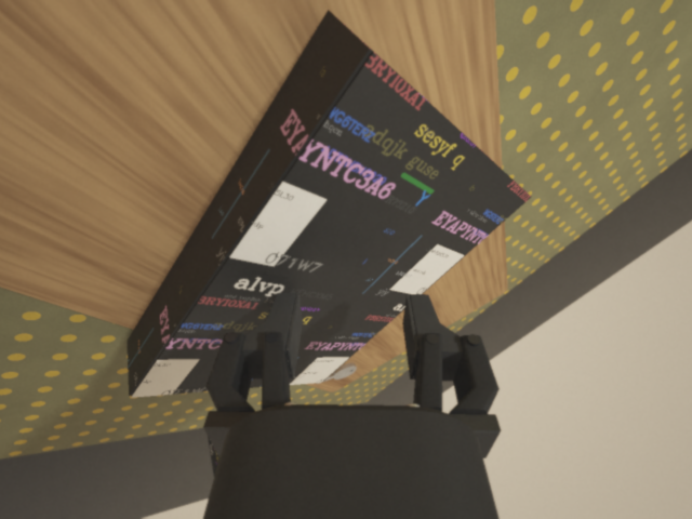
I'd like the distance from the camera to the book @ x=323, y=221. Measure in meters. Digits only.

0.133

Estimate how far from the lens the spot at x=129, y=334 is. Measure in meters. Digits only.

0.189

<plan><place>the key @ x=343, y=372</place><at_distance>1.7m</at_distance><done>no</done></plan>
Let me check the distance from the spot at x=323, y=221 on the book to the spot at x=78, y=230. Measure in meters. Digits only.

0.091

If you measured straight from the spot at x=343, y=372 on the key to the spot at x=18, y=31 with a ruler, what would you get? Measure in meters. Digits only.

0.312

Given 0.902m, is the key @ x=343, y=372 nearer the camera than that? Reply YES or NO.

YES.

